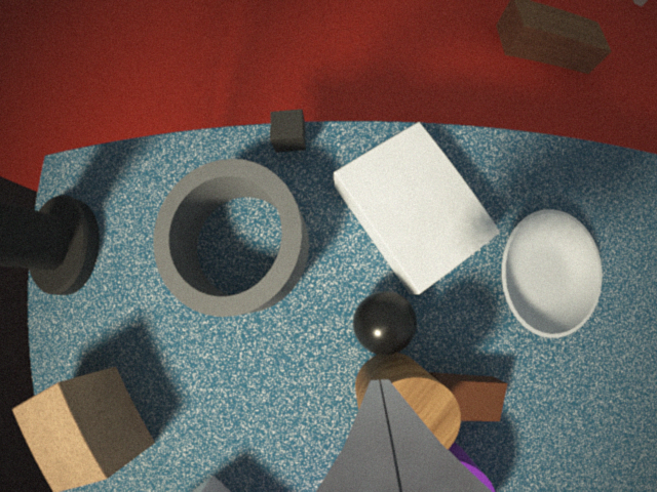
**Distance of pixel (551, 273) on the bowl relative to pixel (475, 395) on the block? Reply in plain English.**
Roughly 11.9 centimeters in a straight line.

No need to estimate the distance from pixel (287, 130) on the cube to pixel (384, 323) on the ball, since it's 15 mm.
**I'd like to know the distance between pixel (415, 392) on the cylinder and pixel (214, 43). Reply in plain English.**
That's roughly 166.2 centimeters.

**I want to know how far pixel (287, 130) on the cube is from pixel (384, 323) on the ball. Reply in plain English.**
I think there's been a mix-up: it looks like 15.1 centimeters, not 15 mm.

